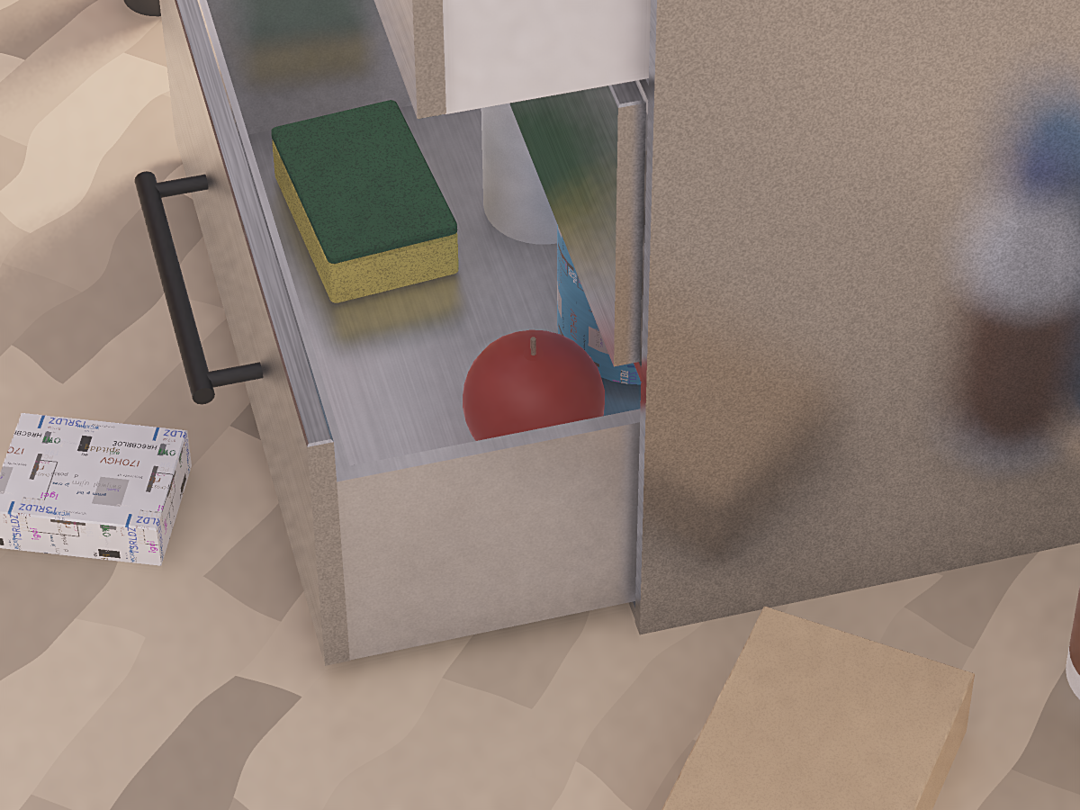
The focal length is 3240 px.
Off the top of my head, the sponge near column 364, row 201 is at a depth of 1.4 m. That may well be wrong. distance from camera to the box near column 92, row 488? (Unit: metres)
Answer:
1.58
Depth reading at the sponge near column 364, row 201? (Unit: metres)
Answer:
1.69
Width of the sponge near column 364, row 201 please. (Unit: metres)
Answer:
0.08
